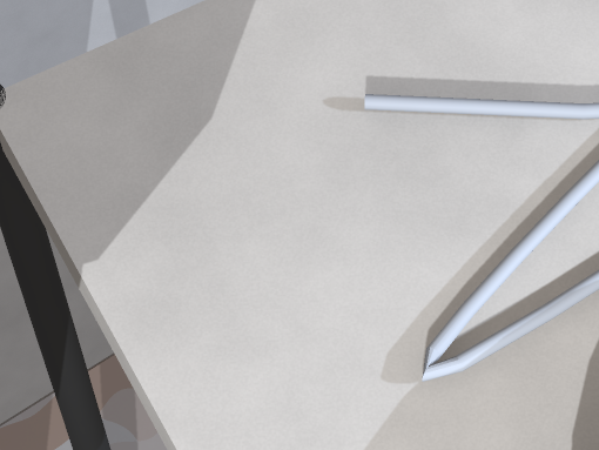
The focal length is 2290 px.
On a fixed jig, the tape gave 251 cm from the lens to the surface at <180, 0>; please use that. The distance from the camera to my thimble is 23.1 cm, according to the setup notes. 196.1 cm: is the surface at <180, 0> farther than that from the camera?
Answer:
yep
